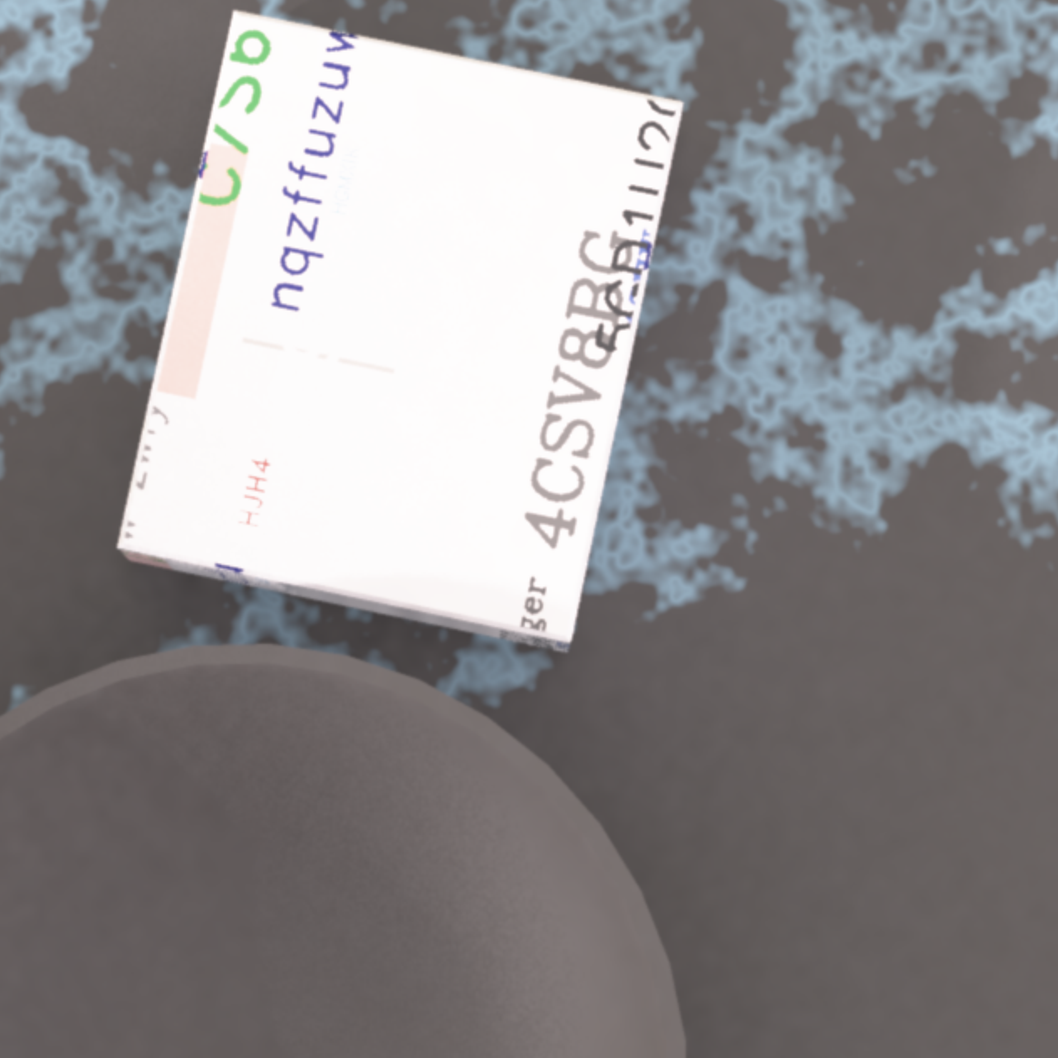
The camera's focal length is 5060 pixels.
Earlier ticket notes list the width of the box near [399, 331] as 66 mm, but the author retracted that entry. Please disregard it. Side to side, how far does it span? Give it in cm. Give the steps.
Distance from the camera ≈ 80.1 cm
Opposite edges: (176, 283), (624, 377)
Apparent span = √((624 - 176)² + (377 - 283)²) = 458 px
Physical span = distance from the camera · apparent span / focal length = 80.1 · 458 / 5060 = 7.3 cm
